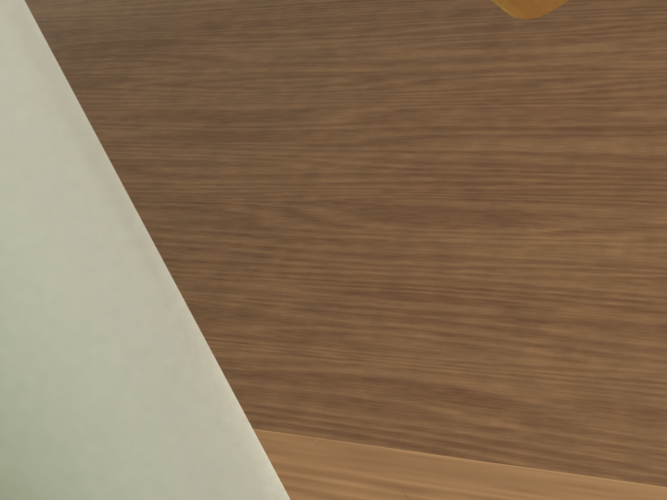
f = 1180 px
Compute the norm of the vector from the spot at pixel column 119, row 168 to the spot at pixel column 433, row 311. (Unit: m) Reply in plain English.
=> Roughly 0.94 meters.
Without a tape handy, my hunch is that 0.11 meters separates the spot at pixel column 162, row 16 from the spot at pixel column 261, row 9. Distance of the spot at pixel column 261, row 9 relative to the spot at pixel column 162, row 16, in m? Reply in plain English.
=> That's roughly 0.3 meters.
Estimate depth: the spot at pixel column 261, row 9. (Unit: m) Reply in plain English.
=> 2.92 meters or so.
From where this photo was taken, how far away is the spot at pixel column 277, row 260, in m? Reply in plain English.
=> Somewhere near 2.18 meters.
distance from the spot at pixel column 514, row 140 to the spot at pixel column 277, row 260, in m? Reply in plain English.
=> 0.51 meters
